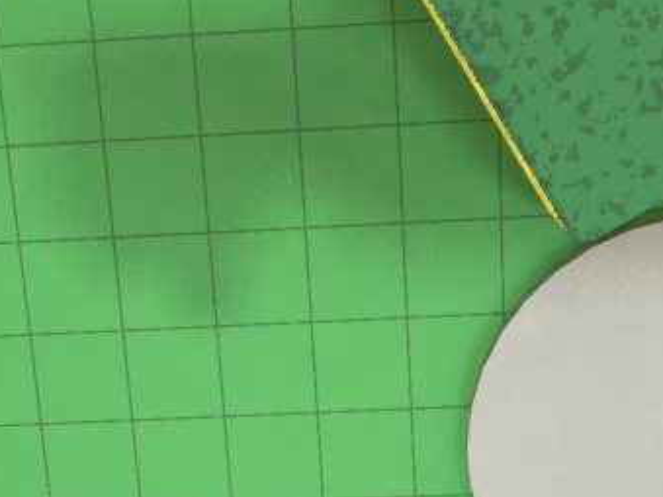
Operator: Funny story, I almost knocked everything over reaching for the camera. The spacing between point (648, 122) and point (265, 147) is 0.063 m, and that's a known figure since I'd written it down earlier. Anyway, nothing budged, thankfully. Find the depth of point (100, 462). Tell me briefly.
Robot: 0.195 m.
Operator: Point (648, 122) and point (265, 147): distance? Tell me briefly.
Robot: The stated value is 0.063 m.
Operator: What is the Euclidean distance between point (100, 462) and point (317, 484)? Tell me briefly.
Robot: 0.04 m
